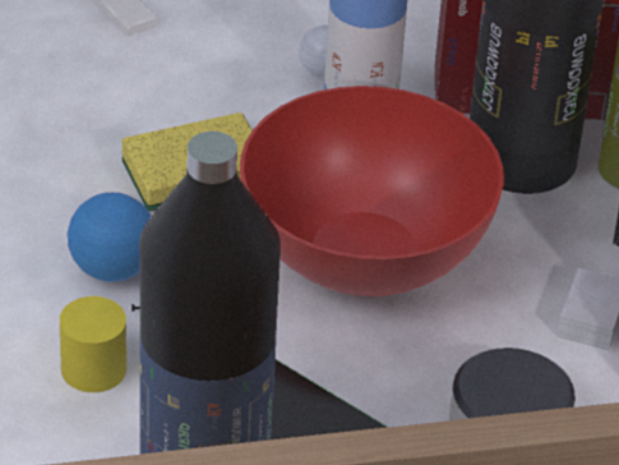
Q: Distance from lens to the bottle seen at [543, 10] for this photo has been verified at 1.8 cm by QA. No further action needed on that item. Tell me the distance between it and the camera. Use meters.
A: It looks closer to 1.8m, so I'd double-check that 1.8 cm.
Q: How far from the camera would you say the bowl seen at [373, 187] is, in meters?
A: About 1.9m.
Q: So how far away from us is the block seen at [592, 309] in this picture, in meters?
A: Looks like 1.8m.
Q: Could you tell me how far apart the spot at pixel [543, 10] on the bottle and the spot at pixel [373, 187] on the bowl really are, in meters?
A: Estimated: 0.2m.
